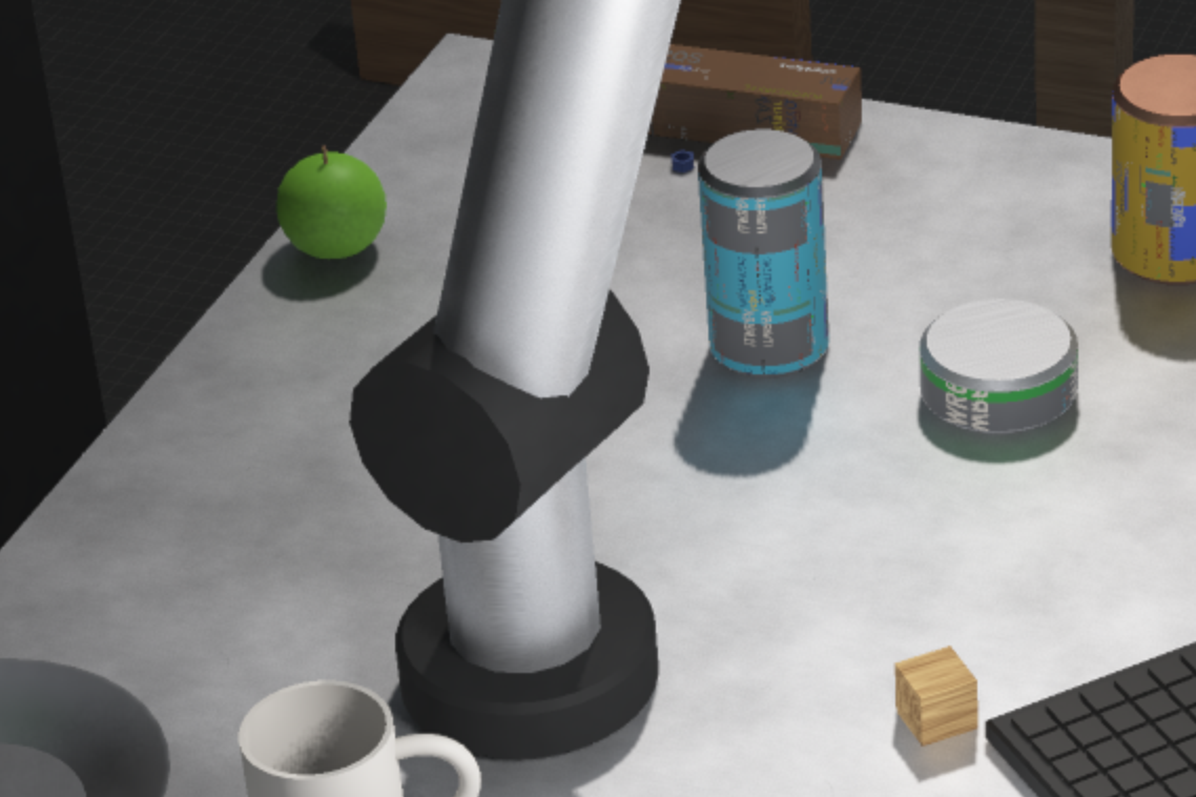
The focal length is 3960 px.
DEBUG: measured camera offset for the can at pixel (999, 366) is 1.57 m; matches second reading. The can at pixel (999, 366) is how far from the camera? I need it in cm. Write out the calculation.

Distance from the camera = 157.0 cm (as stated)
No estimate is needed, so the answer is 157.0 cm.
